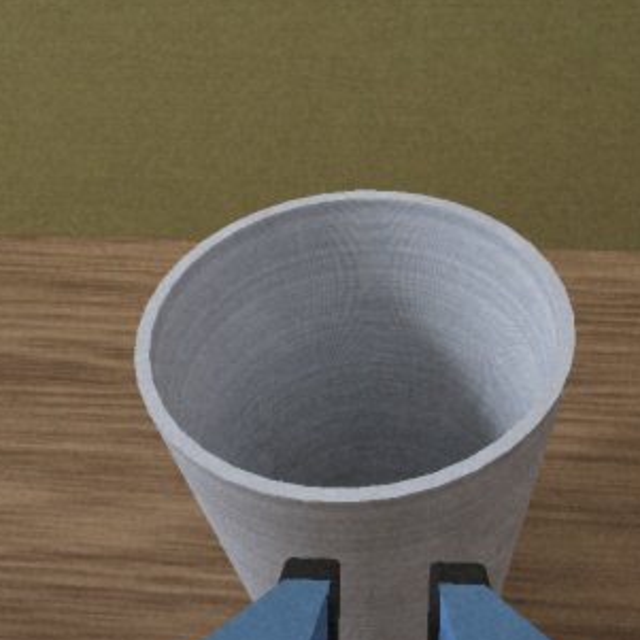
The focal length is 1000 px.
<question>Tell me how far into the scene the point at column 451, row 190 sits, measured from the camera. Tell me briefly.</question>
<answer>68.5 centimetres or so.</answer>
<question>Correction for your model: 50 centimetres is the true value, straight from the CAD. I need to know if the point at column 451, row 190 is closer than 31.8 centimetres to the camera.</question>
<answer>No</answer>
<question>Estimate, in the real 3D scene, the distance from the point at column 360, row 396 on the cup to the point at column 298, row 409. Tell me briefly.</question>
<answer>It comes to 1.3 centimetres.</answer>
